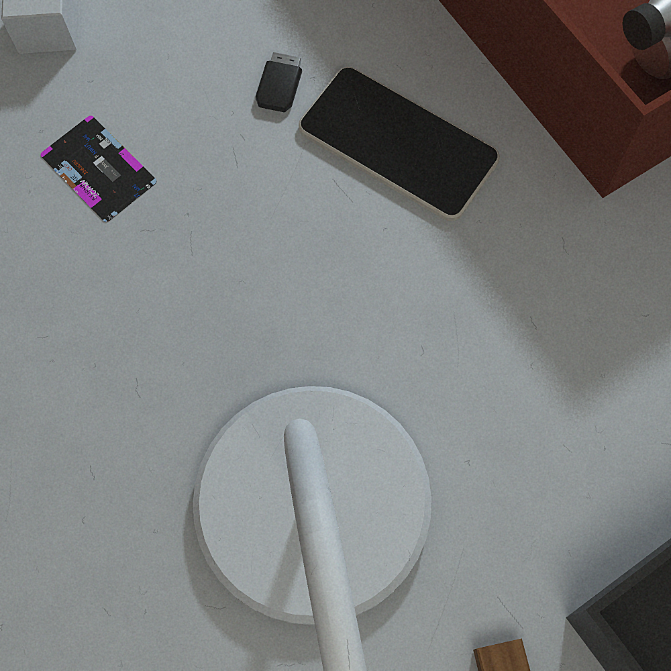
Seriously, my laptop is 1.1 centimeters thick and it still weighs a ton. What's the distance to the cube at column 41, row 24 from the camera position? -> roughly 82 centimeters
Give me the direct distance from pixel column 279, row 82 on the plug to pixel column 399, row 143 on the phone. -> roughly 11.3 centimeters
